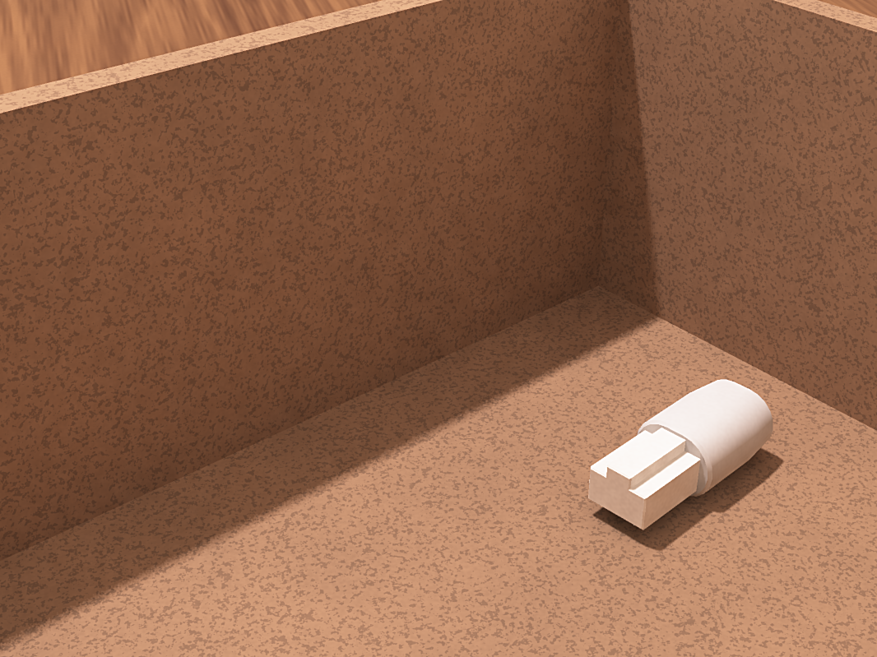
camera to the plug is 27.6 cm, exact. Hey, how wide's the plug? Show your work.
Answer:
Distance from the camera ≈ 27.6 cm, as given
Edges: (652, 417), (707, 490)
Apparent size = √((707 − 652)² + (490 − 417)²) = 91 px
Focal length ≈ 1380 px
Real size = distance from the camera × apparent size ÷ focal length = 27.6 × 91 ÷ 1380 = 1.8 cm
